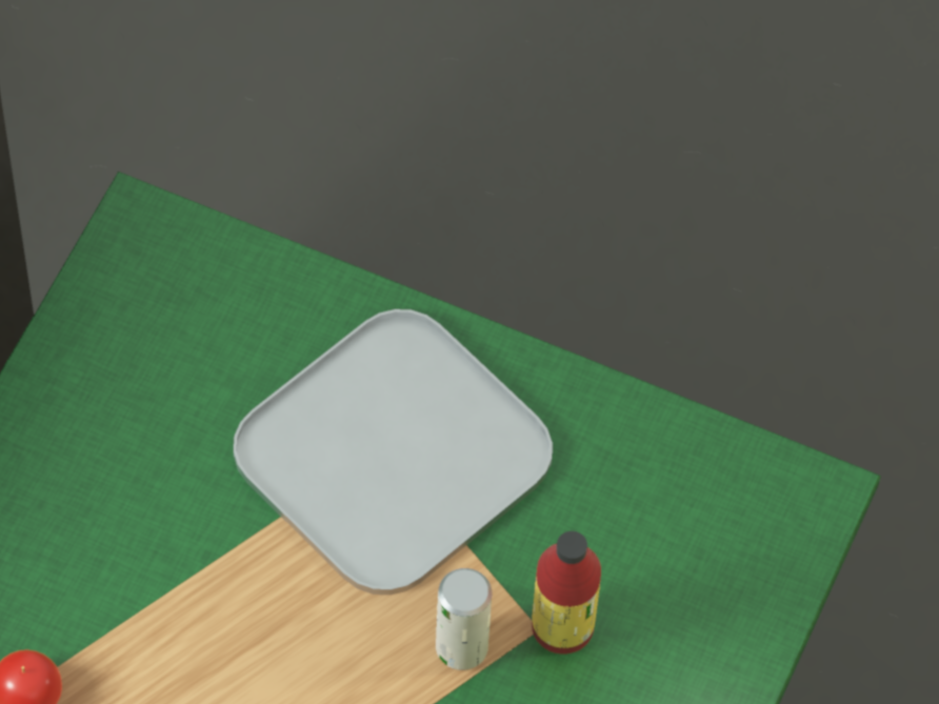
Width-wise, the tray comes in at 0.28 m.
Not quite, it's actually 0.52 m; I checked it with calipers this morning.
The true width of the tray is 0.52 m.
